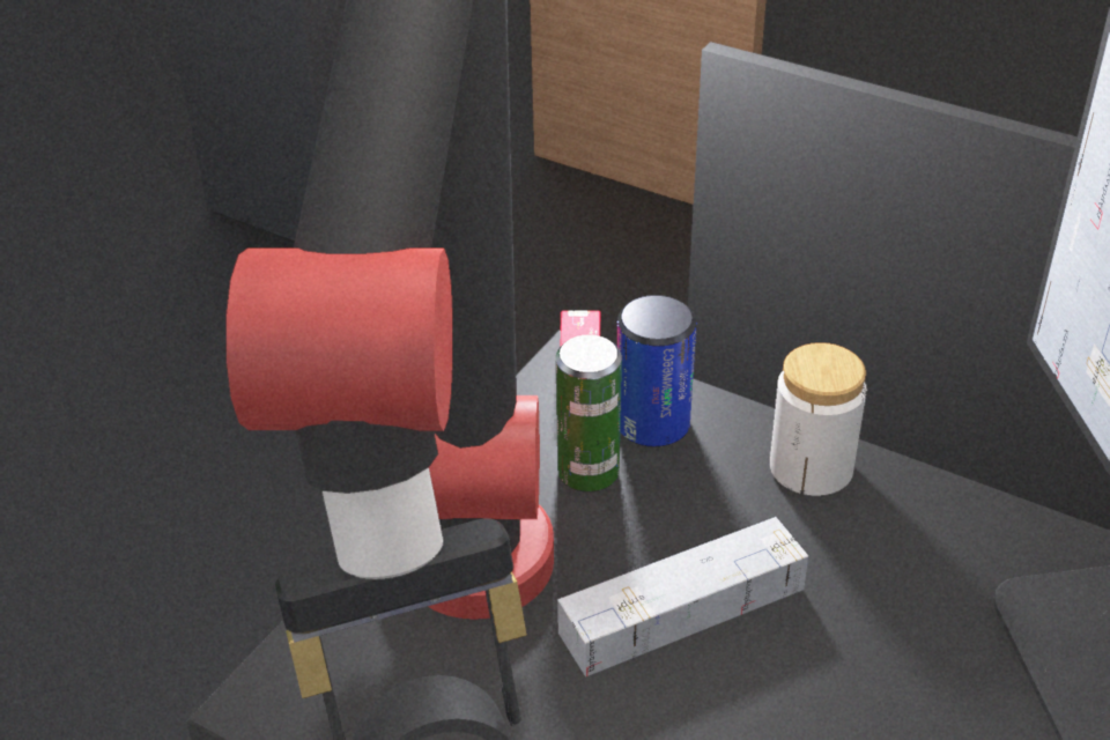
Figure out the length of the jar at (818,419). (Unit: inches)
5
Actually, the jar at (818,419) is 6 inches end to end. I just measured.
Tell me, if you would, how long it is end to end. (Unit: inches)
6
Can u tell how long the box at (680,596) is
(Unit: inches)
9.3
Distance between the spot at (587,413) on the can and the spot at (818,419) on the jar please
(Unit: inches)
8.7
